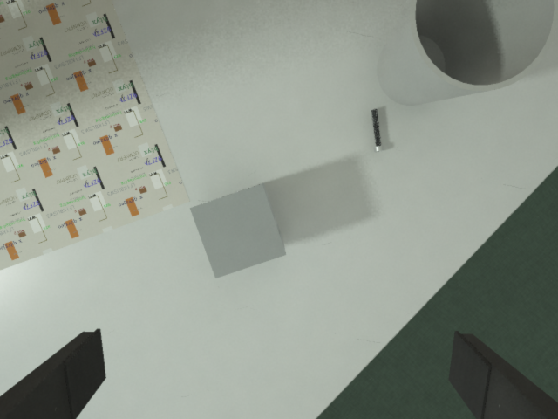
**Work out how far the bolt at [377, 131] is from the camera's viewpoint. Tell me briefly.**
Around 250 mm.

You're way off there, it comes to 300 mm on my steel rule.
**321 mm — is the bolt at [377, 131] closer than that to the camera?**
yes

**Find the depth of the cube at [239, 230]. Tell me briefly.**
That's 252 mm.

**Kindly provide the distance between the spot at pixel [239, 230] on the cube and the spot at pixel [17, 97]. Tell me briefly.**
245 mm

